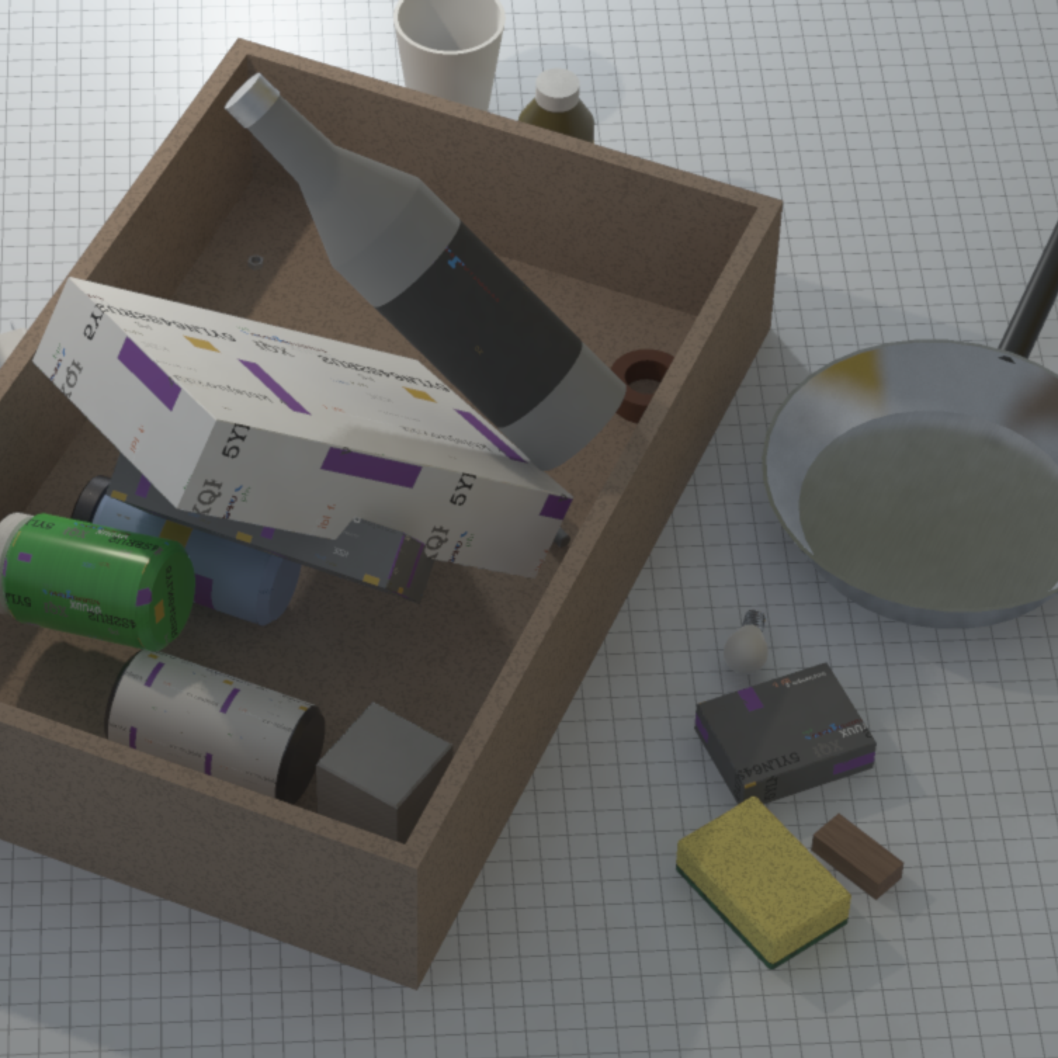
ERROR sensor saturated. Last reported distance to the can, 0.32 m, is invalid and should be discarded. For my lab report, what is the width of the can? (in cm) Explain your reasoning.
Depth ≈ 229.7 cm
Opposite edges: (199, 770), (231, 677)
Apparent size = sqrt((231 - 199)^2 + (770 - 677)^2) = 98 px
Focal length ≈ 3800 px
Real size = depth * apparent size / focal length = 229.7 * 98 / 3800 = 5.9 cm
